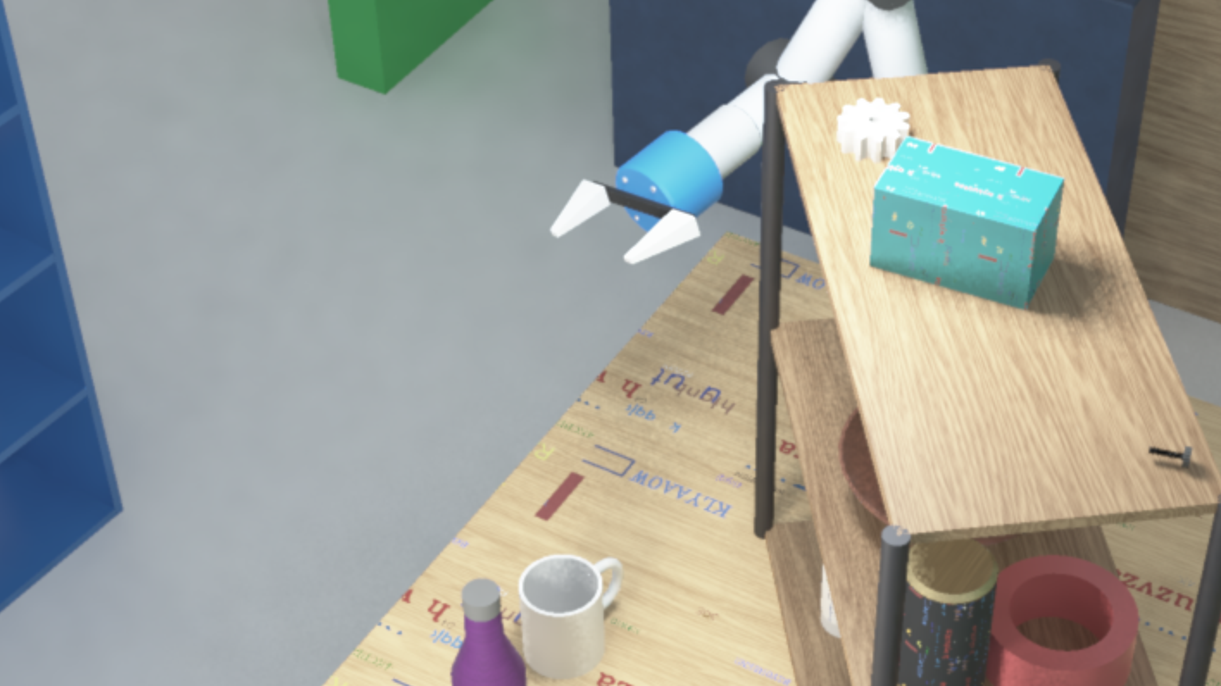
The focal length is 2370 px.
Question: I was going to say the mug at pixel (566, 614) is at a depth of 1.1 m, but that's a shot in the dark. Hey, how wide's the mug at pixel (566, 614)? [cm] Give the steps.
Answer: Distance ≈ 202.8 cm
Edges: (521, 617), (602, 617)
Span in the image = 602 - 521 = 81 px
Actual span = distance × span in the image / focal length = 202.8 × 81 / 2370 = 6.9 cm
